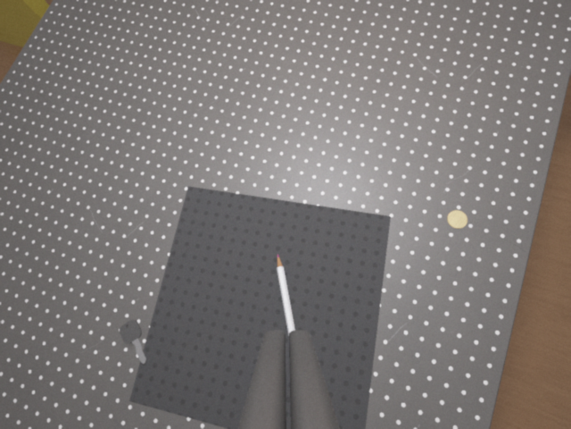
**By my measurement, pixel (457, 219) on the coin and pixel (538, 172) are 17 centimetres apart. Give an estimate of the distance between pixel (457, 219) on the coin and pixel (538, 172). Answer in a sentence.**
From pixel (457, 219) on the coin to pixel (538, 172) it is 17 centimetres.

